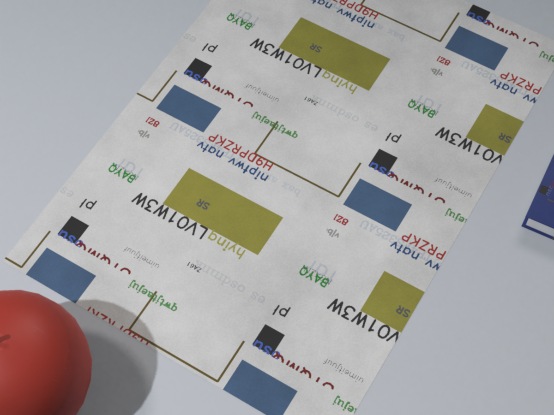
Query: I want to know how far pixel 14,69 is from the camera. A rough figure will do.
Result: 65 centimeters
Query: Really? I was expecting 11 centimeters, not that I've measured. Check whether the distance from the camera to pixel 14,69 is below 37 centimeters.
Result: no
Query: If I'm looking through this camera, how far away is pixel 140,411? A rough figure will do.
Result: 54 centimeters
